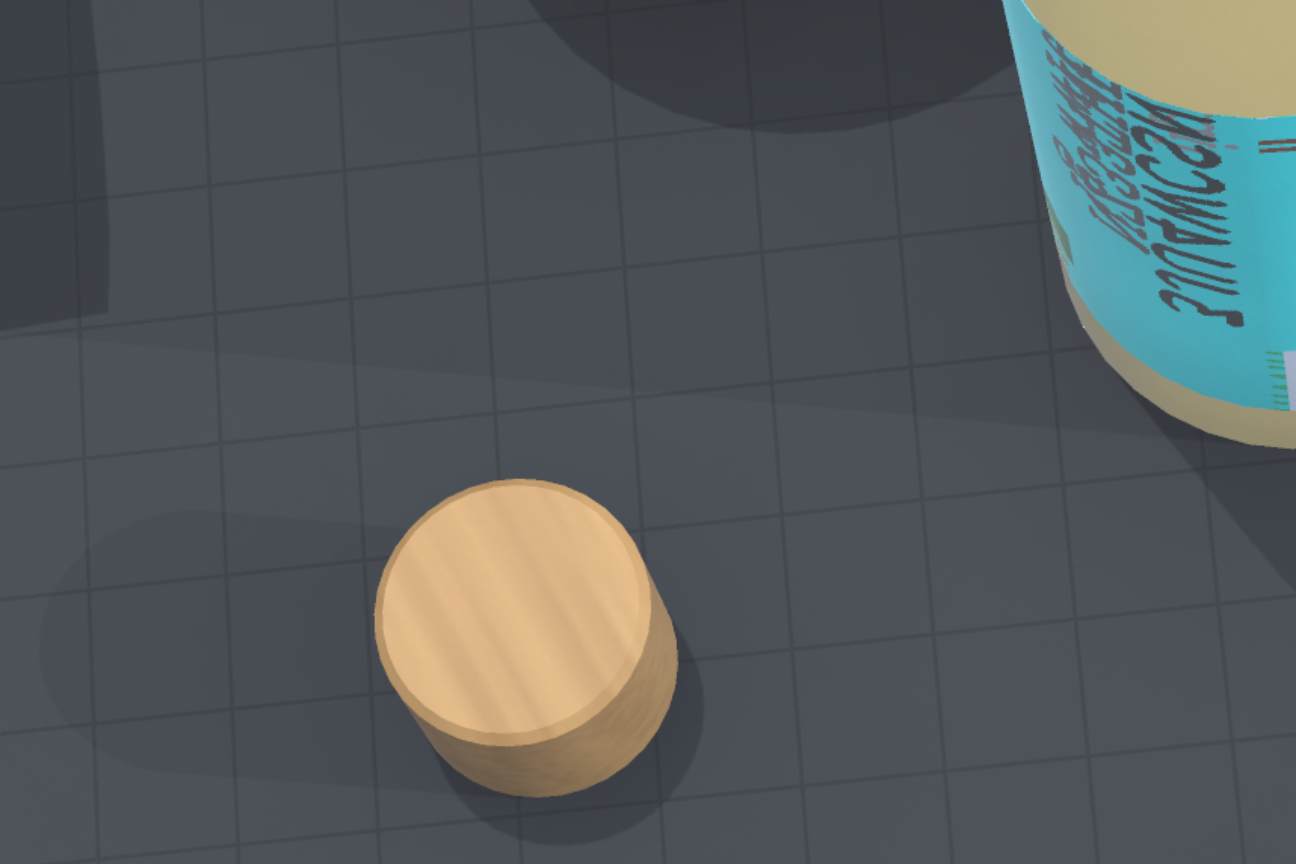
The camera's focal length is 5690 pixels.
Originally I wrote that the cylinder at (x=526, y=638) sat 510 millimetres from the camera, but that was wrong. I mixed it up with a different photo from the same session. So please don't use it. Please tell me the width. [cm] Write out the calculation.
Depth ≈ 71.3 cm
Edge pixels: (412, 714), (642, 561)
Span in pixels = √((642 − 412)² + (714 − 561)²) = 276 px
Real span = depth × span in pixels / focal length = 71.3 × 276 / 5690 = 3.5 cm
